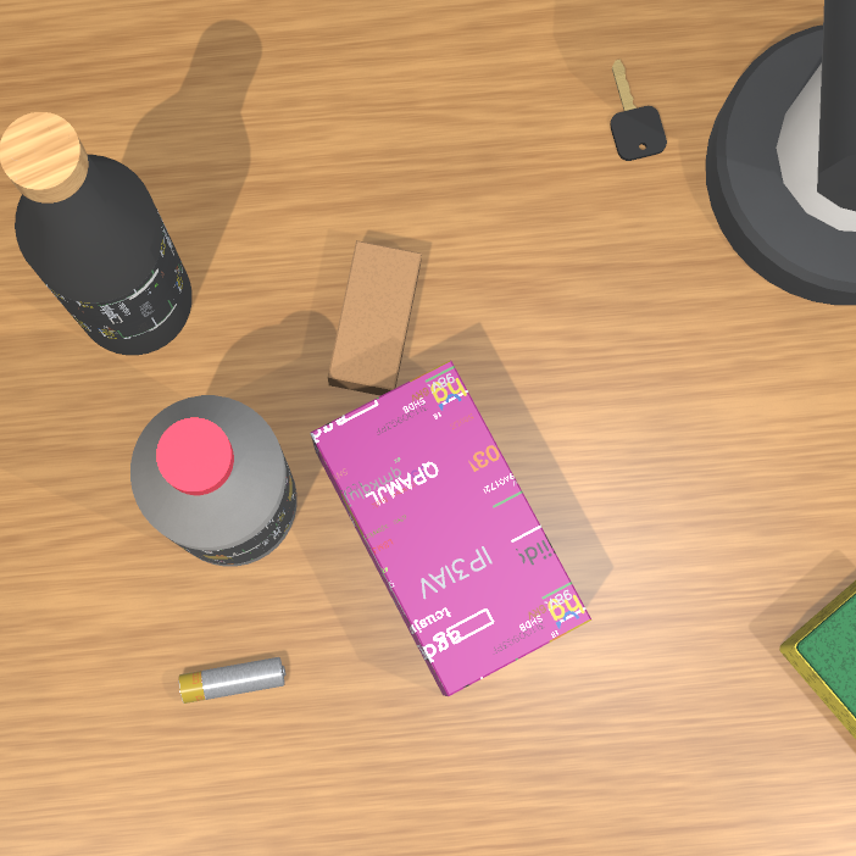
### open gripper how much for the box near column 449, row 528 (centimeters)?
roughly 8 cm

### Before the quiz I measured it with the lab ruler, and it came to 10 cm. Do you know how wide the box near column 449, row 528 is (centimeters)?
10 cm

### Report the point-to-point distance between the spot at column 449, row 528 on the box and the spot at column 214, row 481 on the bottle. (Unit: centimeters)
roughly 18 cm

